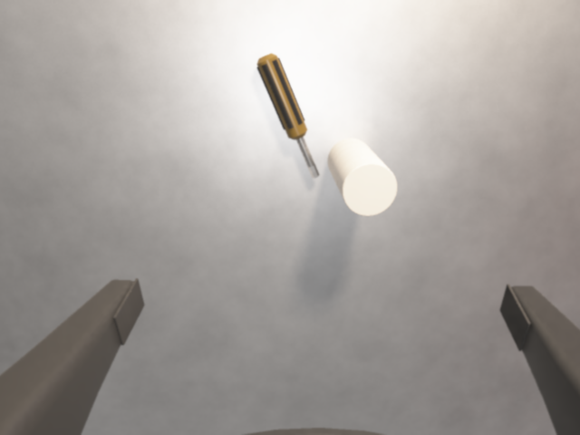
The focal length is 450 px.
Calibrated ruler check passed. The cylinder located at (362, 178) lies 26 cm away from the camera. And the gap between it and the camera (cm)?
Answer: 26
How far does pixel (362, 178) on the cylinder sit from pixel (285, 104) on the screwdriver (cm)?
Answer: 8
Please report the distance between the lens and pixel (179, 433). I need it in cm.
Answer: 42
